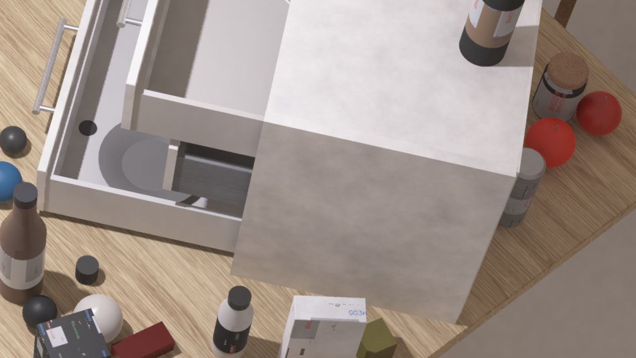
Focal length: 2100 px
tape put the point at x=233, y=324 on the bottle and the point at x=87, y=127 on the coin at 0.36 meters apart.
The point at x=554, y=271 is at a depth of 3.43 meters.
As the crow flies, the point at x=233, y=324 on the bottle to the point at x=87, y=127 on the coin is 0.36 meters.
